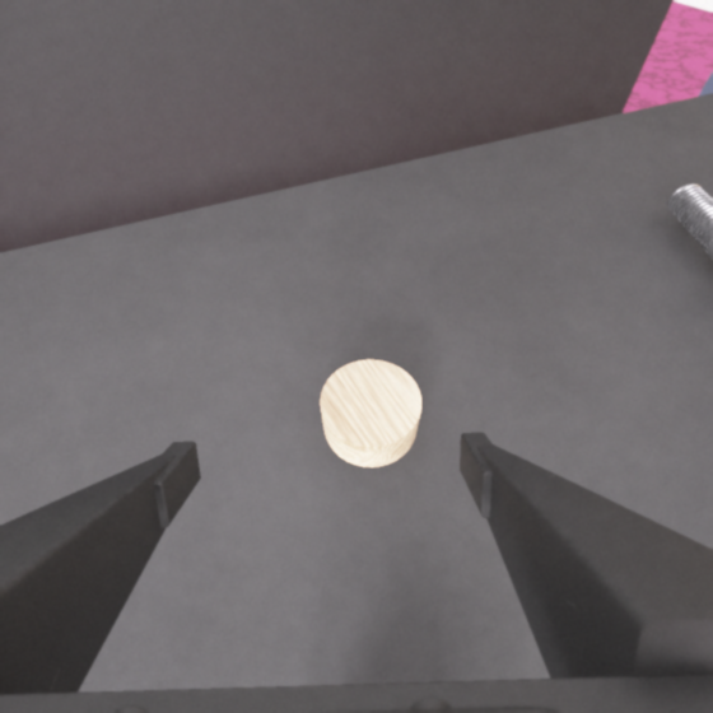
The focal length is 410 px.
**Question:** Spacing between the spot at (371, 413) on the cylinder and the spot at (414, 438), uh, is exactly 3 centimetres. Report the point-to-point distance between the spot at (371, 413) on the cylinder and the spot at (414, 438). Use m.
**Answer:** 0.03

